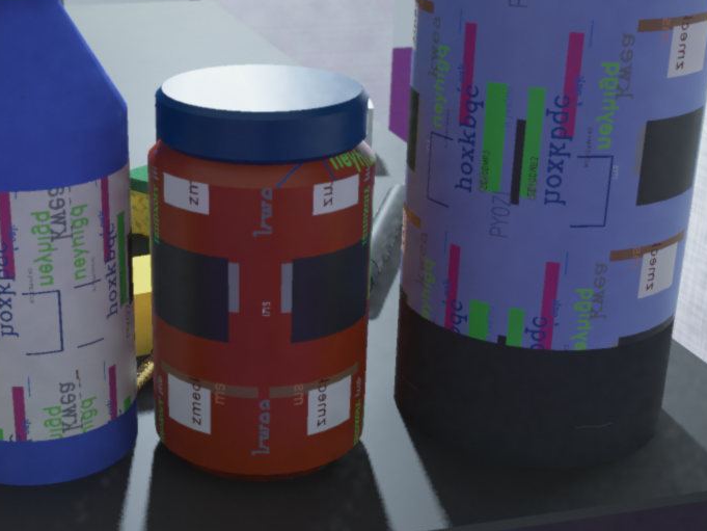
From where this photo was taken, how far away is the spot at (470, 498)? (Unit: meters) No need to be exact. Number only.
0.36
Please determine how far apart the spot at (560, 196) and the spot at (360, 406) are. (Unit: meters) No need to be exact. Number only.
0.09
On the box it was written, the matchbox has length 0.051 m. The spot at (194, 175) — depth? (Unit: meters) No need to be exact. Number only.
0.33
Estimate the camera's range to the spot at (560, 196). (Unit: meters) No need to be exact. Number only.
0.35
